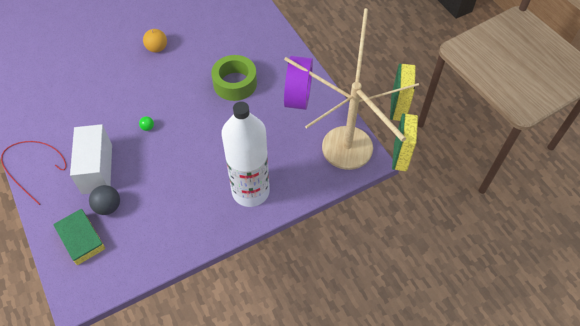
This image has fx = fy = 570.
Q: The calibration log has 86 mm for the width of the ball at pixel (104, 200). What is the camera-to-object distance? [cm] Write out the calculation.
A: Real size ≈ 8.6 cm, as given
Opposite edges: (89, 200), (119, 200)
Apparent size = 119 - 89 = 30 px
Distance = focal length × real size / apparent size = 570 × 8.6 / 30 = 163.4 cm
